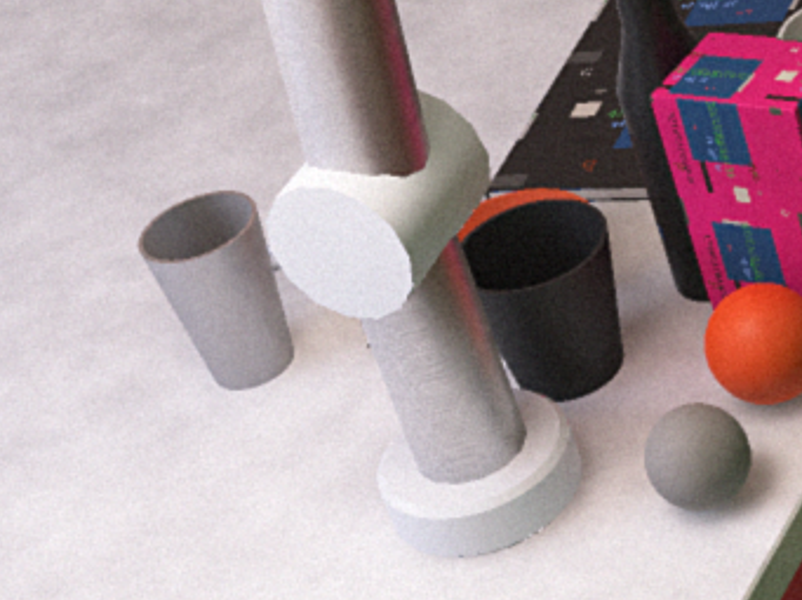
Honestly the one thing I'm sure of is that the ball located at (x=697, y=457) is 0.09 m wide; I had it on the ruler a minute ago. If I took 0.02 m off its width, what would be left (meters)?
That comes to 0.07 m.

